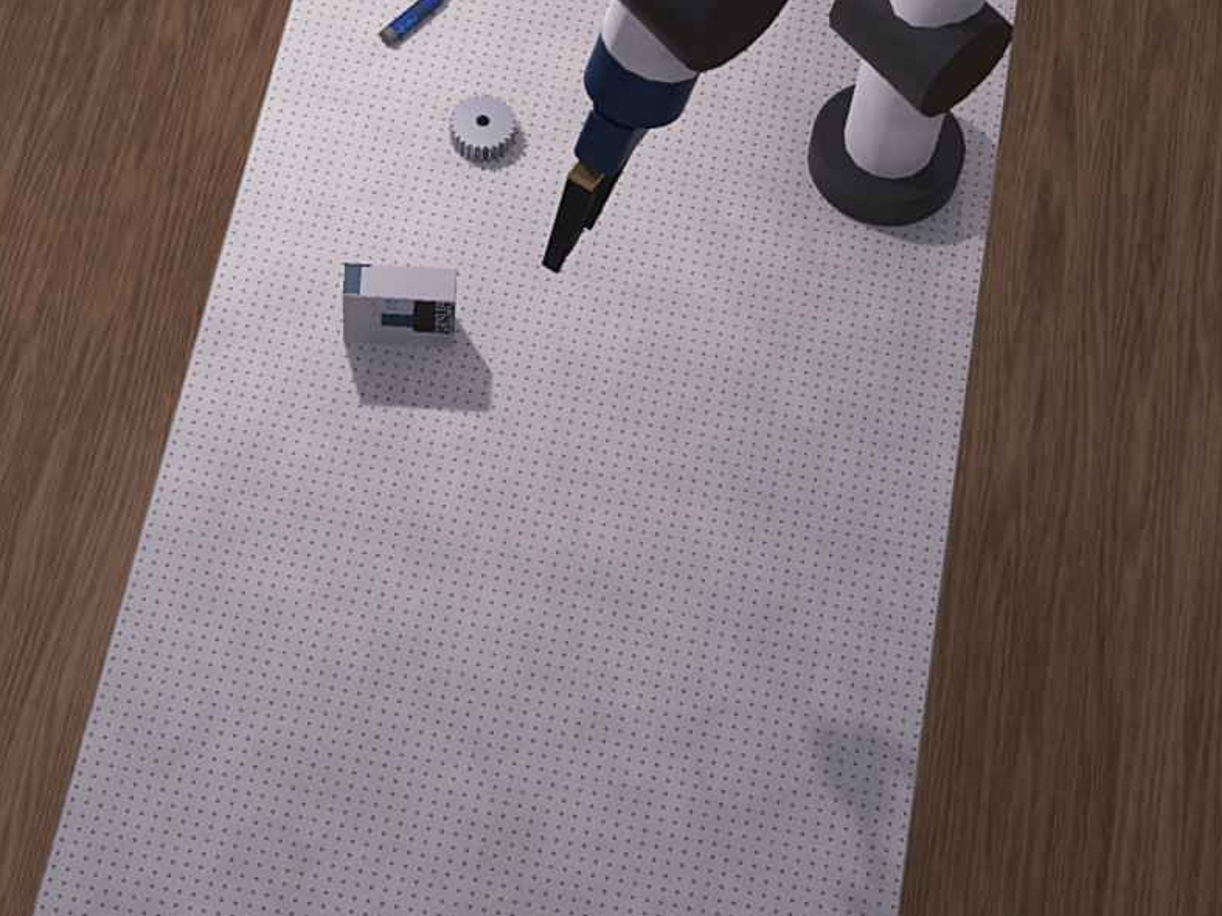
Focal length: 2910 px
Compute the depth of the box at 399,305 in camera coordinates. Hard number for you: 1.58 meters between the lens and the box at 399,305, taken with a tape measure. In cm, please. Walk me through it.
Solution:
Distance = 158.0 cm (as stated)
So the depth is 158.0 cm.
